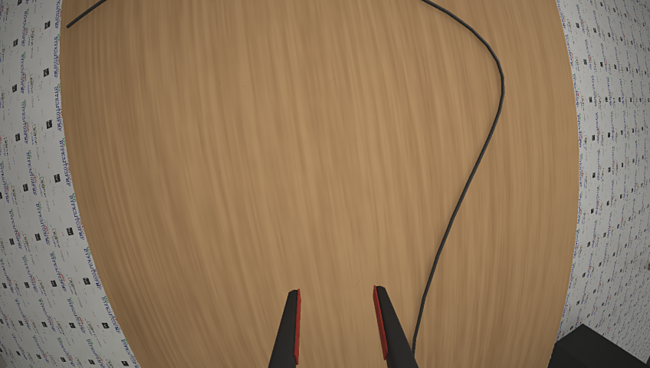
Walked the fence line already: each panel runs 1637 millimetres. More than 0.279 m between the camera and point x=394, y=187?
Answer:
No
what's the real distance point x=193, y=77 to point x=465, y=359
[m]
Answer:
0.398 m
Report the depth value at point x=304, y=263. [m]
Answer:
0.24 m
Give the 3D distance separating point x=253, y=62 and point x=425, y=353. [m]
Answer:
0.32 m
